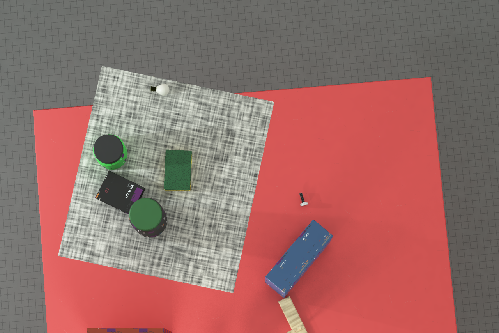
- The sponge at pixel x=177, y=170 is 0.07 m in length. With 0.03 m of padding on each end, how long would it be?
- Going by the figure you gave, it's 0.13 m.
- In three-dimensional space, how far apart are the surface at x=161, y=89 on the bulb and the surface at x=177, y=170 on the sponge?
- It comes to 0.14 m.
